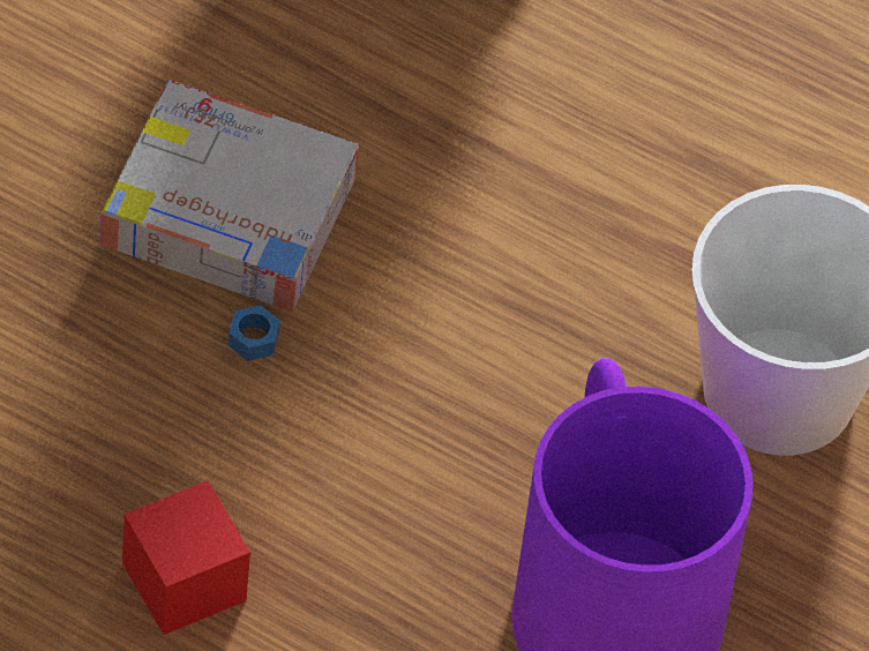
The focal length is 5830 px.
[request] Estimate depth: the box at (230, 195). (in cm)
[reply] 244 cm
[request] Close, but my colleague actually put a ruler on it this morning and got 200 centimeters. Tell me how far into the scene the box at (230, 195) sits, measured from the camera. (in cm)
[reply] 200 cm
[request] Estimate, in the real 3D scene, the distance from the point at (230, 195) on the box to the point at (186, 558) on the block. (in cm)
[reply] 15 cm
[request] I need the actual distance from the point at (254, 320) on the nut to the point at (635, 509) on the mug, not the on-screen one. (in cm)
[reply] 15 cm
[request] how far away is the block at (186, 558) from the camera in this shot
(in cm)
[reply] 191 cm
